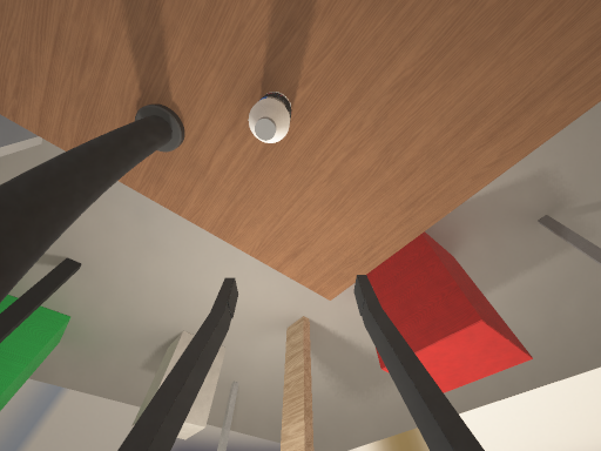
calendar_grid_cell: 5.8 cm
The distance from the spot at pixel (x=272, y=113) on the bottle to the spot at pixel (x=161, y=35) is 26.3 cm.
